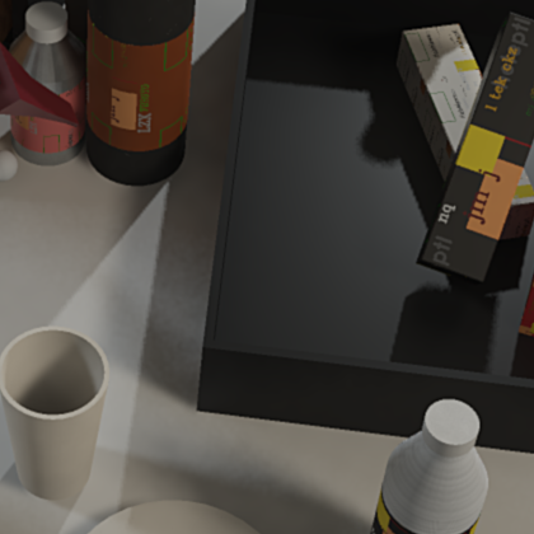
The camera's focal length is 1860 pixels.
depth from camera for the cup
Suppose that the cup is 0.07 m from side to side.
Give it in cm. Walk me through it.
Real size ~ 7.0 cm (from the question)
Endpoints: (6, 423), (103, 402)
Size in the image = sqrt((103 - 6)**2 + (423 - 402)**2) = 99 px
Distance from the camera = focal length * real size / size in the image = 1860 * 7.0 / 99 = 131.5 cm
